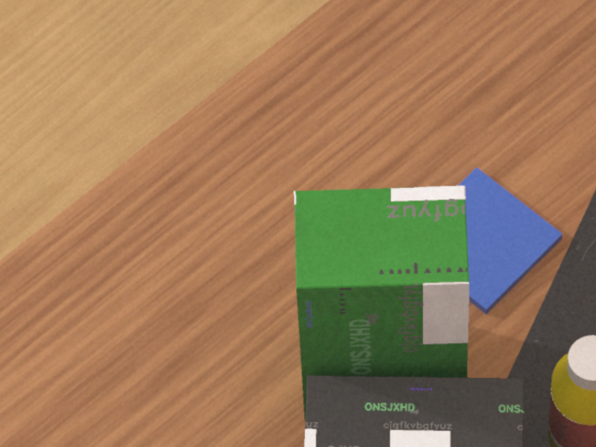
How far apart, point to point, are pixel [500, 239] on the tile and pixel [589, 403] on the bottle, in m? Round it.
0.2 metres

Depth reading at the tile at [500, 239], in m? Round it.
2.4 metres

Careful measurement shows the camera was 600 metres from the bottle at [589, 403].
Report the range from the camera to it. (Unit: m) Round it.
Roughly 2.3 metres. The 600 metres figure must have the wrong number or unit.

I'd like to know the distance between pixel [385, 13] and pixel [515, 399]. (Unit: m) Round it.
0.3 metres

